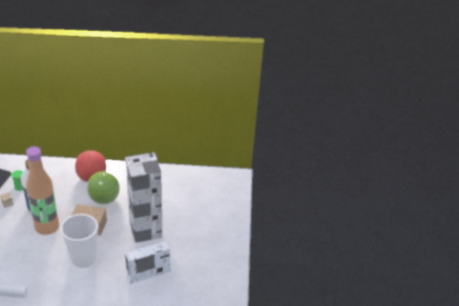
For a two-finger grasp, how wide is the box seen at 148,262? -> 0.1m
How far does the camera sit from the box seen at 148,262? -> 1.53m
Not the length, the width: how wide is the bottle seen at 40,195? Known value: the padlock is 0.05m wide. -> 0.06m
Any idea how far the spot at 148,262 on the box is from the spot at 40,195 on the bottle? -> 0.29m
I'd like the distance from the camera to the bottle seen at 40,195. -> 1.58m
